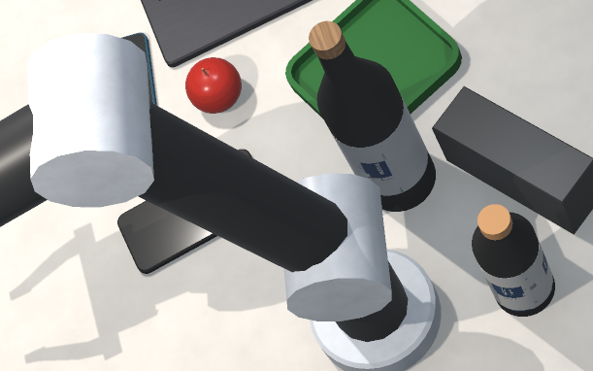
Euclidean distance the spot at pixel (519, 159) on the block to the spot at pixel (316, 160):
0.24 meters
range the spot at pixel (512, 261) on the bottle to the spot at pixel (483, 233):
0.04 meters
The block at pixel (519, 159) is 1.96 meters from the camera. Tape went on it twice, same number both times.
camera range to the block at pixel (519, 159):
1.96 meters
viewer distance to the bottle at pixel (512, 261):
1.86 meters
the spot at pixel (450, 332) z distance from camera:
1.99 meters
